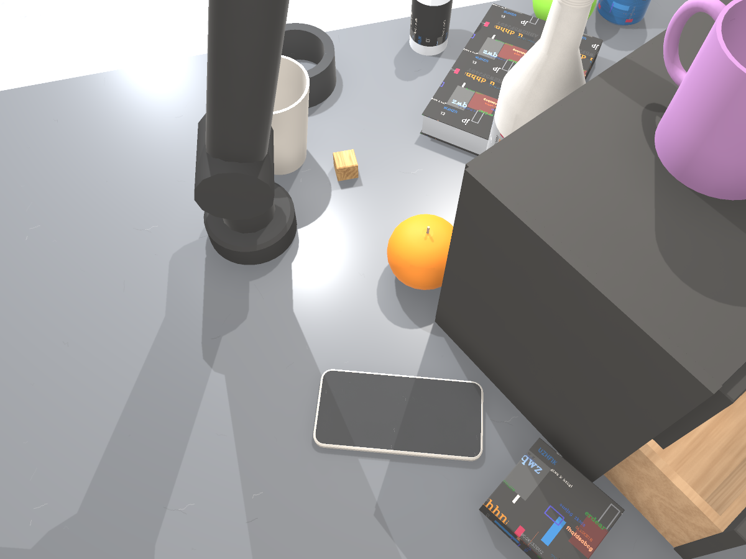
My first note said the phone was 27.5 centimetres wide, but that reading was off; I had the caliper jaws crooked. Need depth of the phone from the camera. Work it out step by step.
True size: about 7.6 cm
Opposite edges: (396, 454), (404, 375)
Apparent size = sqrt((404 - 396)^2 + (454 - 375)^2) = 79 px
Focal length: about 650 px
Distance = focal length * true size / apparent size = 650 * 7.6 / 79 = 62.5 cm
